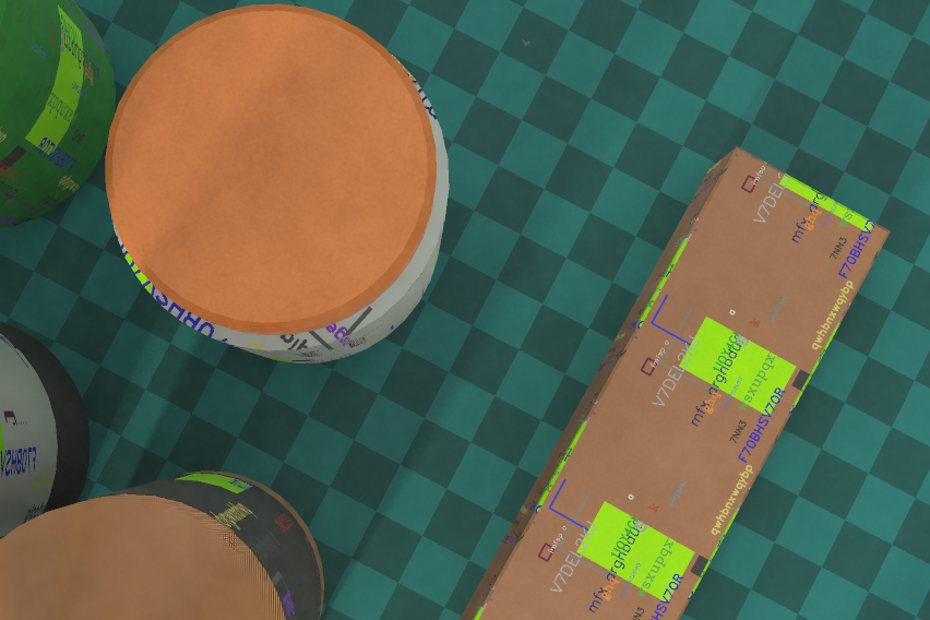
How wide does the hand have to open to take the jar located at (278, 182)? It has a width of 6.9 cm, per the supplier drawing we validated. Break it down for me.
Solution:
Physical span = 6.9 cm (from the question)
No estimate is needed, so the answer is 6.9 cm.
